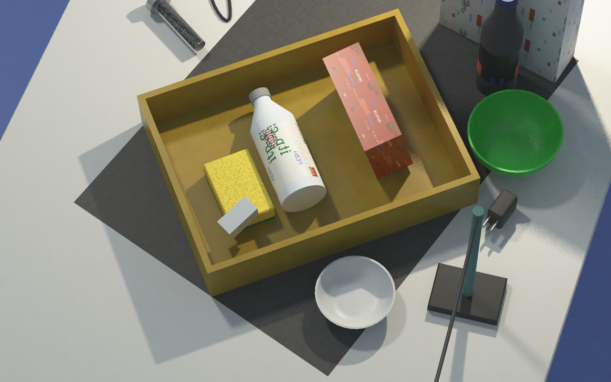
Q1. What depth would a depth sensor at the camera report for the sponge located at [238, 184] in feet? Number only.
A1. 8.9

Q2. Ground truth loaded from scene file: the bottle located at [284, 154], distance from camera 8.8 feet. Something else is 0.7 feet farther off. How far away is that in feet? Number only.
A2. 9.5

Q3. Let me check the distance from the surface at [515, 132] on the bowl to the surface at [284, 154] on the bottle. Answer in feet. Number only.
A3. 1.1

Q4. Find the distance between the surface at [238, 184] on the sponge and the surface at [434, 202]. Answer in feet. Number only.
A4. 0.9

